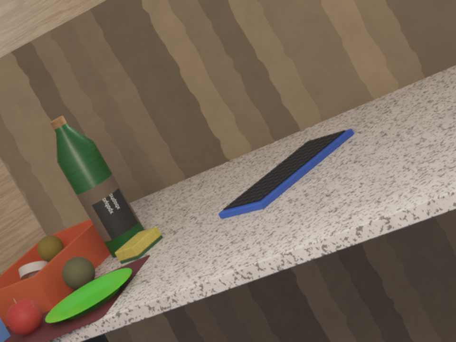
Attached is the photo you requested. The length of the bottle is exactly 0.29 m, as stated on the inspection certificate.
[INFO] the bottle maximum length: 0.29 m
